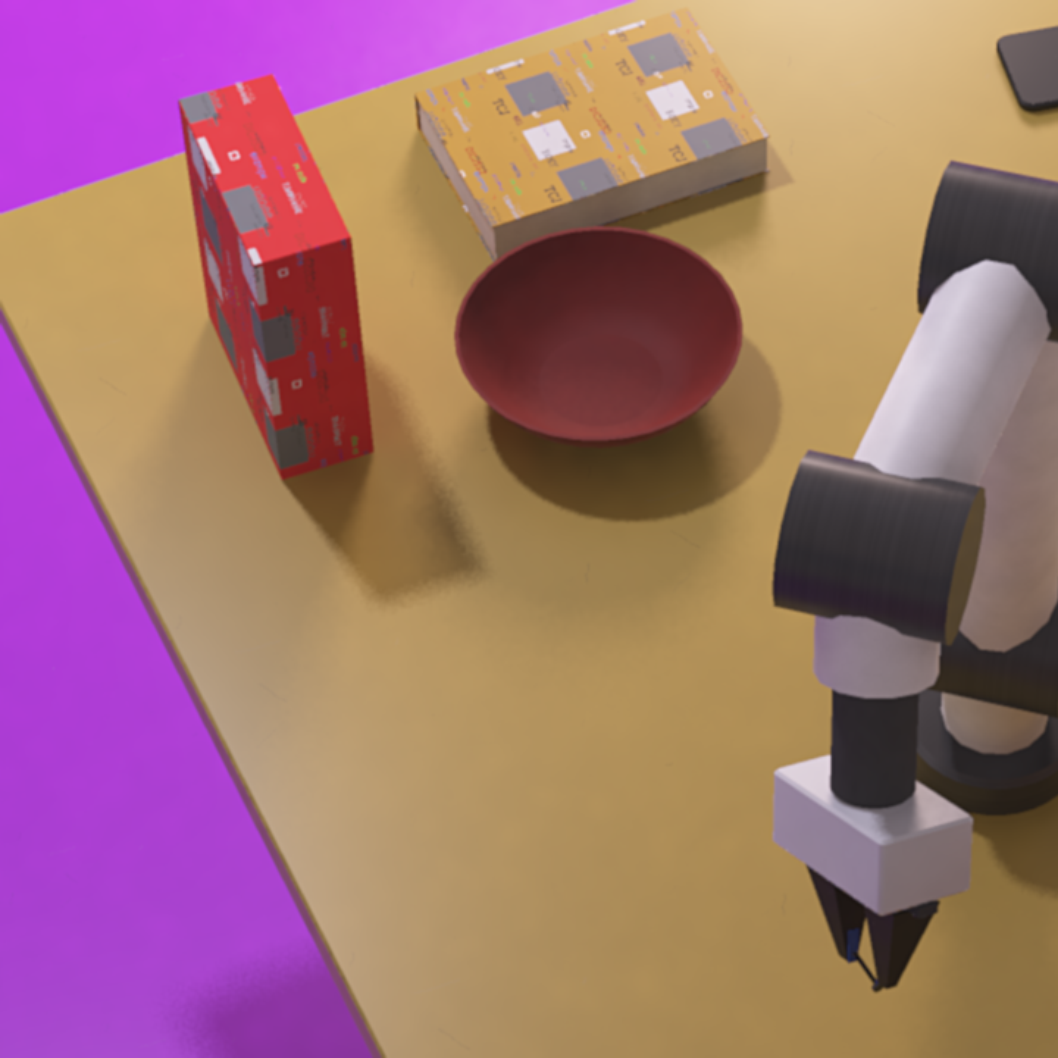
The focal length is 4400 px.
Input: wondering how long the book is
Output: 0.7 feet
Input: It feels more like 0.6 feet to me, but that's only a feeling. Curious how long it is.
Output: 0.7 feet
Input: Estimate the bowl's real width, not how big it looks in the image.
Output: 0.6 feet
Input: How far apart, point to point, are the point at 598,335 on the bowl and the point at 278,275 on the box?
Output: 0.9 feet
